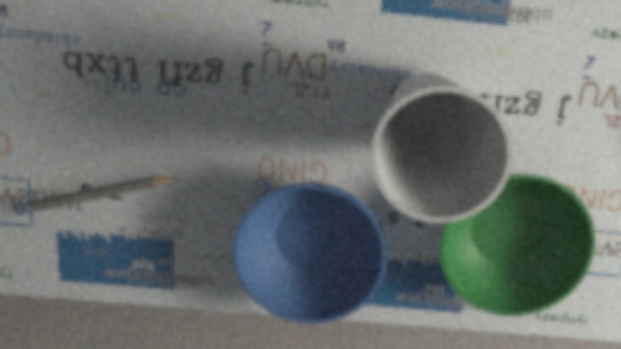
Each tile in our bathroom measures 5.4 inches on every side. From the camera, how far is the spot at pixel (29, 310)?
Relative to the camera, the spot at pixel (29, 310) sits at a depth of 44.2 inches.
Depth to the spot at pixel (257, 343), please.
Seen from the camera, the spot at pixel (257, 343) lies at a depth of 41.3 inches.
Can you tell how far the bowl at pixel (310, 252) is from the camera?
The z-distance from the camera to the bowl at pixel (310, 252) is 18.8 inches.
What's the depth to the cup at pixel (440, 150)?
The cup at pixel (440, 150) is at a depth of 16.9 inches.
